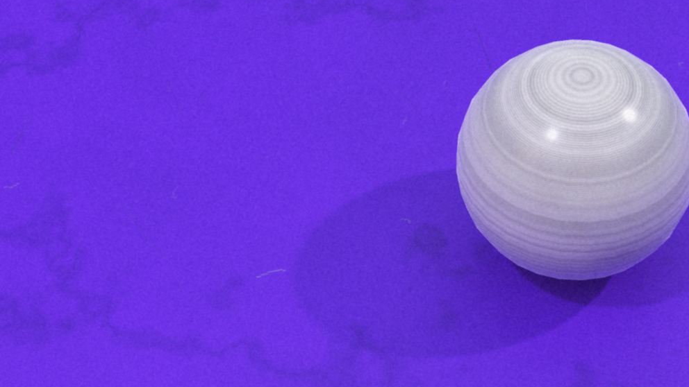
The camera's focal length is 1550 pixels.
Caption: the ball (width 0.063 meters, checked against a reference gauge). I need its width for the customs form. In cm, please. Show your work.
Physical span ≈ 6.3 cm (from the question)
Answer: 6.3 cm
